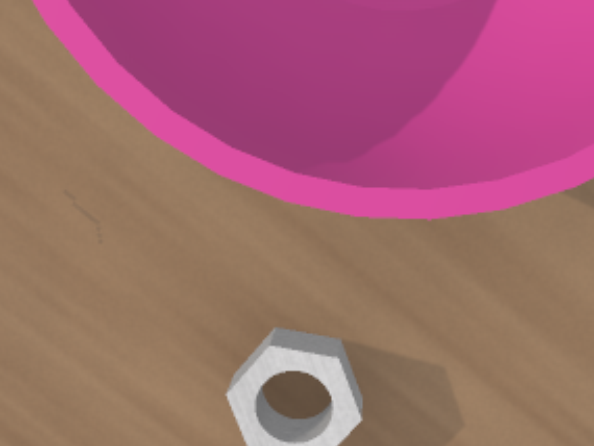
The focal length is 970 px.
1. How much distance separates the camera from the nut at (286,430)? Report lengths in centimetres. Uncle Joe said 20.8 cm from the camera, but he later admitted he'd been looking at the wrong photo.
13.3 cm
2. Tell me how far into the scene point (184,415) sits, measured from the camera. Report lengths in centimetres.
13.9 cm
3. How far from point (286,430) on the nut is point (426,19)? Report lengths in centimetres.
5.7 cm
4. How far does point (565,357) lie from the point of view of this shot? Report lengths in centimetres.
13.3 cm
